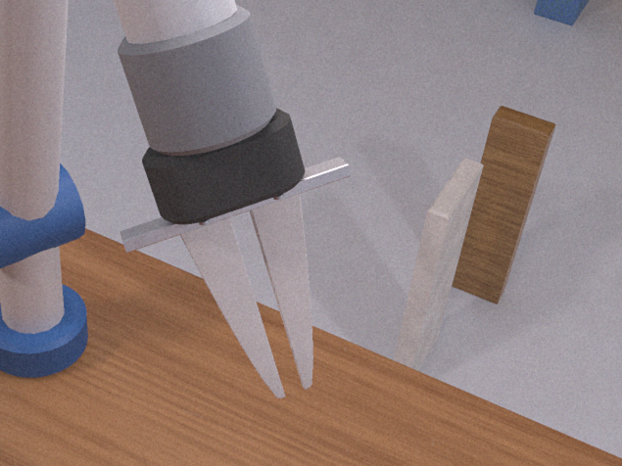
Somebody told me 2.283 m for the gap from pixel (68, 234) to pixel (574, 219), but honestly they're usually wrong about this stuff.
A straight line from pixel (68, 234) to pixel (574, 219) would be 1.748 m long.
